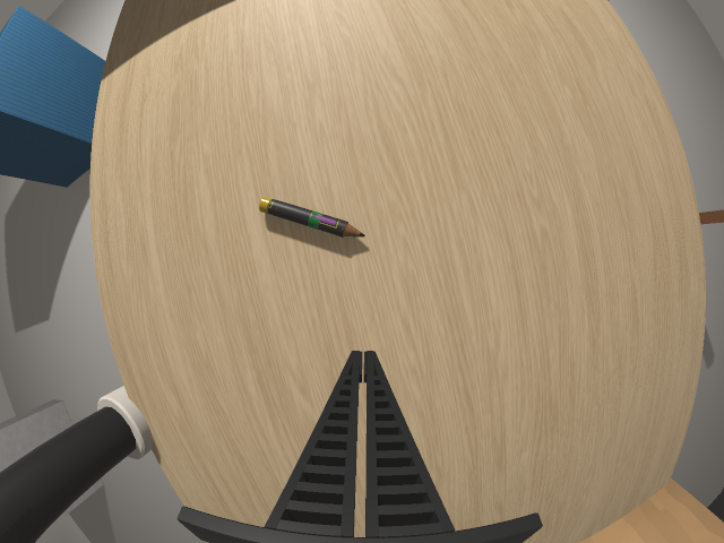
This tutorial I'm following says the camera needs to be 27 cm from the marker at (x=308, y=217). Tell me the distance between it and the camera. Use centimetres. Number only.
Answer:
21.4
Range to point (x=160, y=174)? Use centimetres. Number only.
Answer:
23.5
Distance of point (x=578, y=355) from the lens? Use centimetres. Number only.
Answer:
21.8
